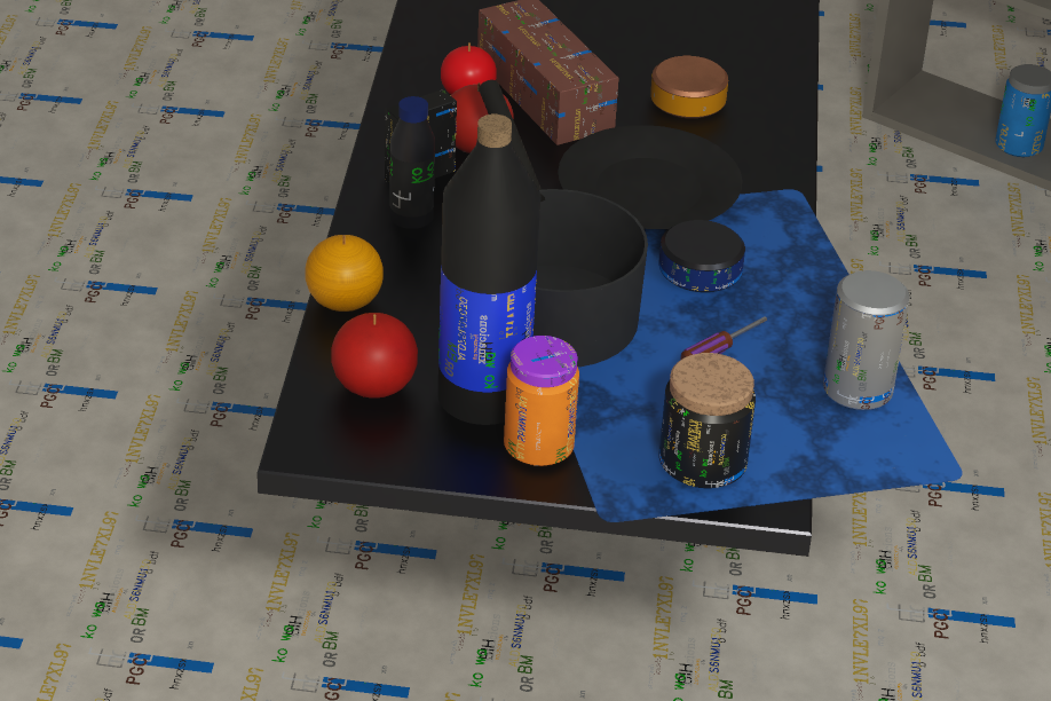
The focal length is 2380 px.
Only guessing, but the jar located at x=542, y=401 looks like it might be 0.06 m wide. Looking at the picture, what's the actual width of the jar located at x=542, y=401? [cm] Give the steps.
Distance from the camera ≈ 215.4 cm
Endpoints: (506, 398), (576, 403)
Span in pixels = √((576 - 506)² + (403 - 398)²) = 70 px
Physical span = distance from the camera × span in pixels / focal length = 215.4 × 70 / 2380 = 6.3 cm
